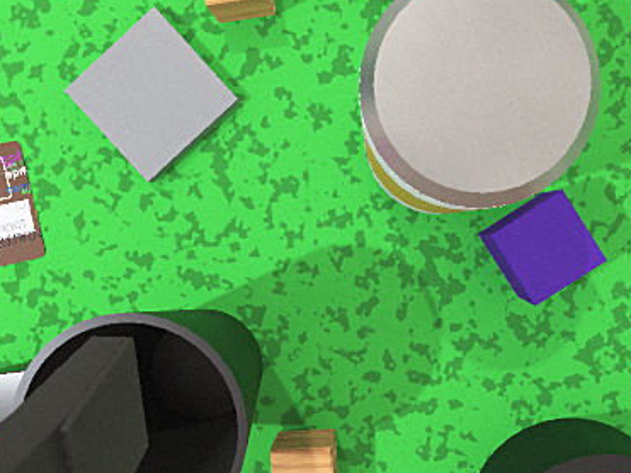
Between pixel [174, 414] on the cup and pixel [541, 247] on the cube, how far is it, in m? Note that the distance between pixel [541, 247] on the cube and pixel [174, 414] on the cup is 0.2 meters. 0.2 meters
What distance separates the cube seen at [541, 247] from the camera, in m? 0.294 meters
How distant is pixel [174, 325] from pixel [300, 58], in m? 0.165 meters
